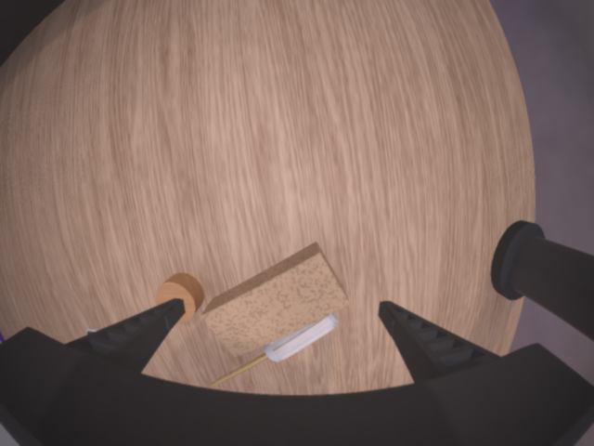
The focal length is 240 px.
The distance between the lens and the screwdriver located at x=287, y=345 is 19 centimetres.
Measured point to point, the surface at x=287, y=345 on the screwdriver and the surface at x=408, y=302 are 12 centimetres apart.
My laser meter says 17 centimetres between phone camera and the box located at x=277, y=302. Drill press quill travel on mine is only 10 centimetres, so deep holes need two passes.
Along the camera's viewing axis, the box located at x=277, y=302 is 17 centimetres out.
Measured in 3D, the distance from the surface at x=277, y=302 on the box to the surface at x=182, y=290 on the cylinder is 8 centimetres.
